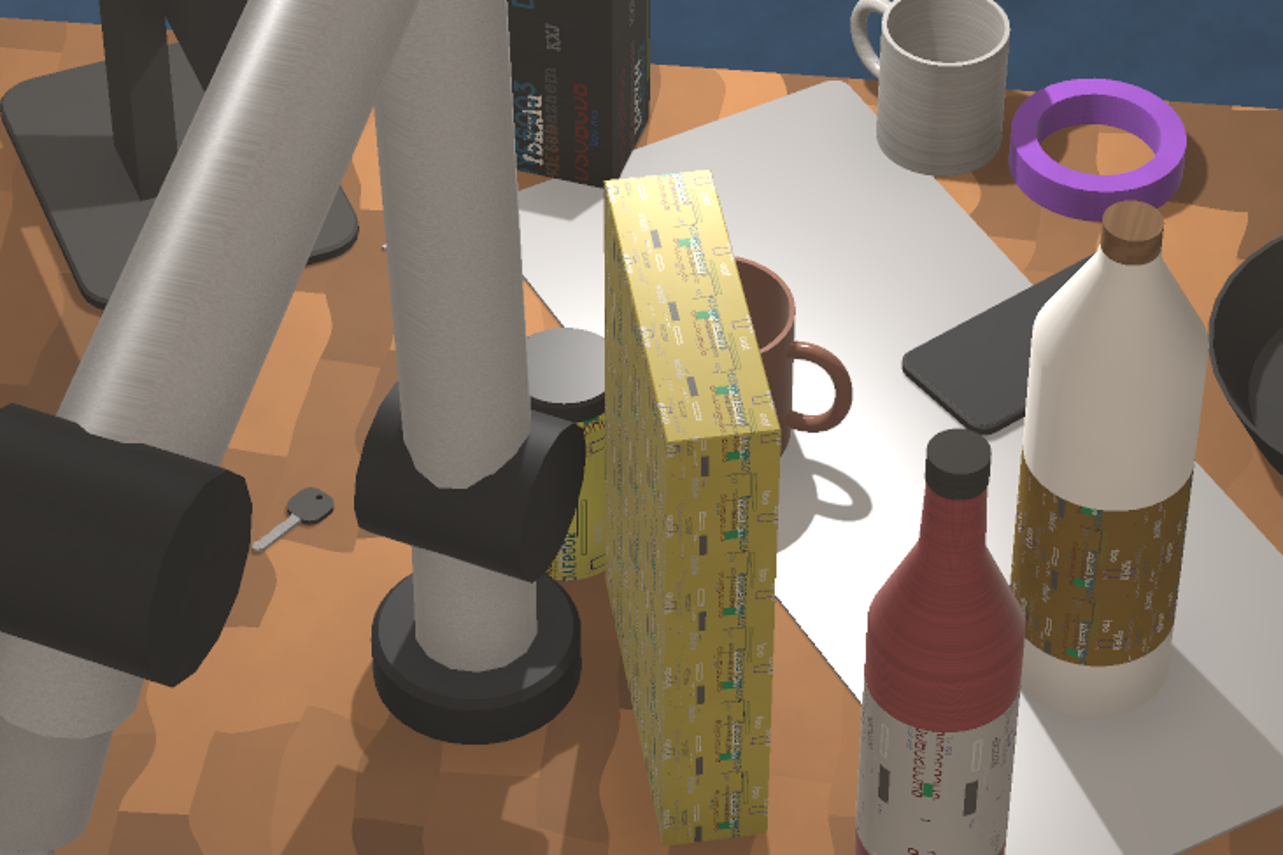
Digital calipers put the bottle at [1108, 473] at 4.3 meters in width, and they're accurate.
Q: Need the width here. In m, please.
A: It looks closer to 0.09 meters, so I'd double-check that 4.3 meters.
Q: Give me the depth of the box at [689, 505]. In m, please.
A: 1.98 meters
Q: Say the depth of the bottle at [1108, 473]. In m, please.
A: 2.09 meters
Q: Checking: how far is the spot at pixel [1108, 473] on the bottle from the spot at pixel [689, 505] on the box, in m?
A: 0.24 meters
